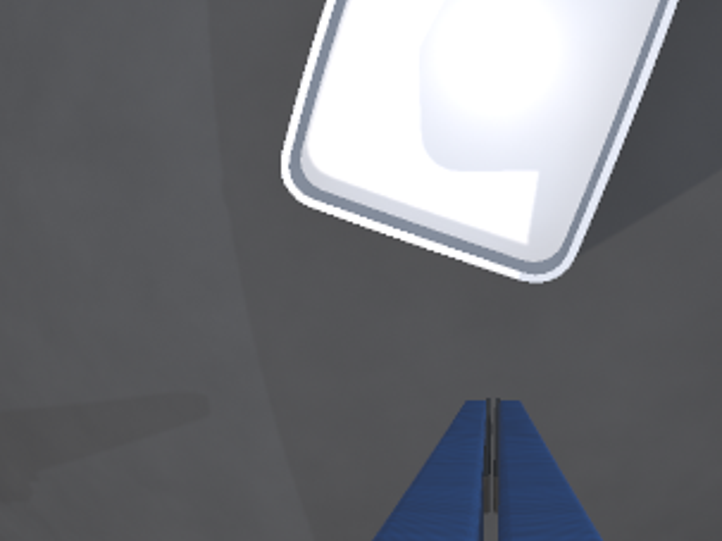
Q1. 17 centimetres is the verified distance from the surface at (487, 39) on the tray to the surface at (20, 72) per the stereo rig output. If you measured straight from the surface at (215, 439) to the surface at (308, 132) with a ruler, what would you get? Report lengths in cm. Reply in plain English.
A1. The 3D distance between the surface at (215, 439) and the surface at (308, 132) comes to 13 centimetres.

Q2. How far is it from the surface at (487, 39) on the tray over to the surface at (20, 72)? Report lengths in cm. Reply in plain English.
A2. The straight-line distance between the surface at (487, 39) on the tray and the surface at (20, 72) is 17 centimetres.

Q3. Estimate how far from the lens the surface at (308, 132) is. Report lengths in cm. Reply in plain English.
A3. The camera is separated from the surface at (308, 132) by 15 centimetres.

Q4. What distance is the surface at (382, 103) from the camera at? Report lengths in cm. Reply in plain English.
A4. The z-distance from the camera to the surface at (382, 103) is 14.2 centimetres.

